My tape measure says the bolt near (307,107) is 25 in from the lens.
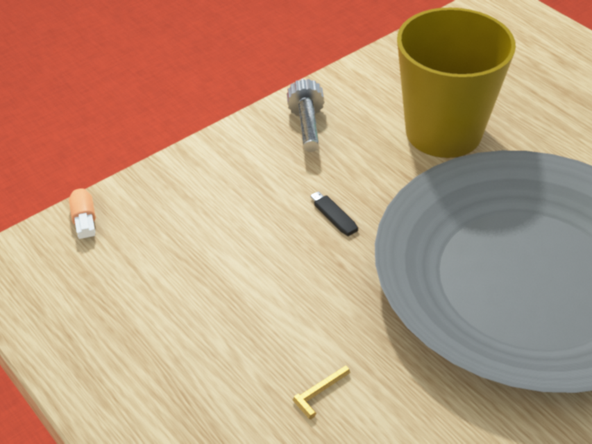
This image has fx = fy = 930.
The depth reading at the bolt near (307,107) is 25 in.
